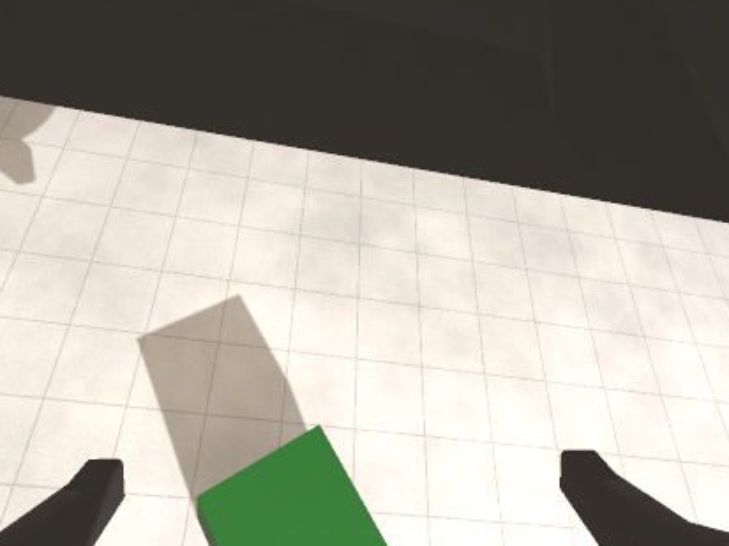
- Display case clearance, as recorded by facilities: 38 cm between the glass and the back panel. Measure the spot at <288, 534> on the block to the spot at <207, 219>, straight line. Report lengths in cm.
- 14.4 centimetres.
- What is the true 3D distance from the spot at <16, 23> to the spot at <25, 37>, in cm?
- 4.7 centimetres.
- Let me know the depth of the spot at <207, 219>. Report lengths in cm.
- 25.9 centimetres.
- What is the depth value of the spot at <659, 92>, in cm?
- 148.9 centimetres.
